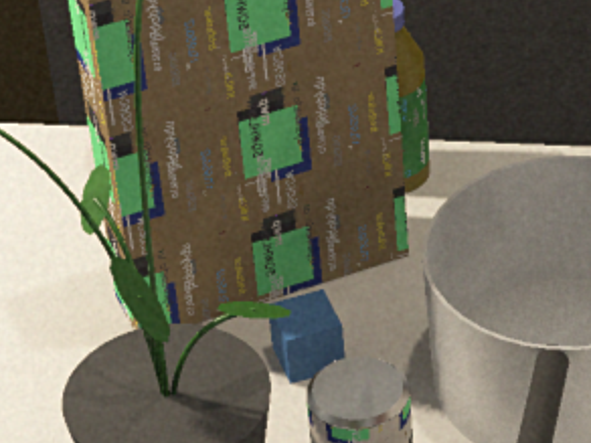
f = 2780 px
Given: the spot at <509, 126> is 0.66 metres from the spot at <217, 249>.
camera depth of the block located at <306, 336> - 2.32 metres
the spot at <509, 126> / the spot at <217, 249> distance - 0.66 metres
